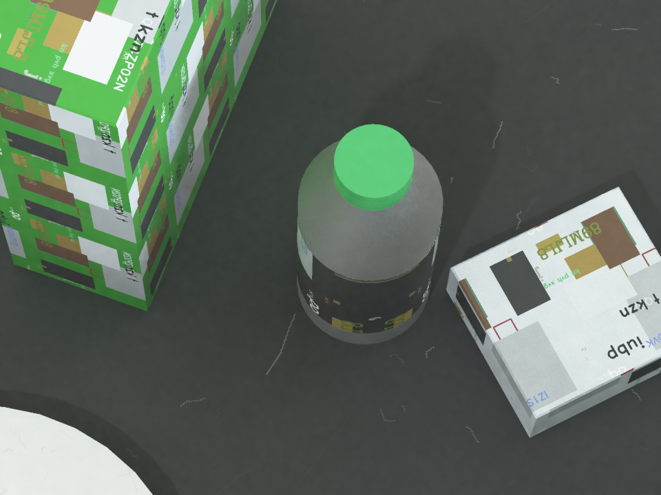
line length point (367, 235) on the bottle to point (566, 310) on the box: 115 millimeters.
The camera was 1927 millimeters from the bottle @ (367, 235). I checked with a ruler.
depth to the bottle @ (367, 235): 1927 millimeters.
